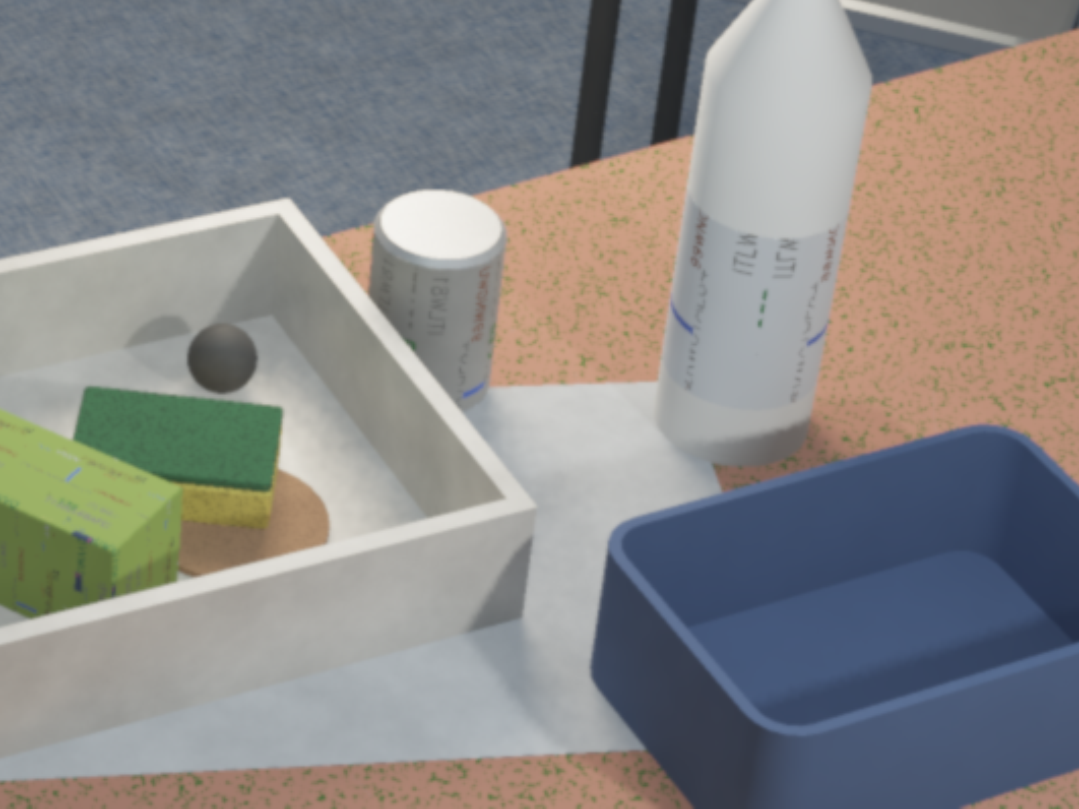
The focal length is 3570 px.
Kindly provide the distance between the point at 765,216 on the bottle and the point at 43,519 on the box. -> 0.42 m
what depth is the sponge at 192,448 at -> 1.91 m
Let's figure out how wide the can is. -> 0.07 m
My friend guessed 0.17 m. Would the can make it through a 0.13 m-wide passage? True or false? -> True
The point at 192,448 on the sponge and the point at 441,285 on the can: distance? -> 0.17 m
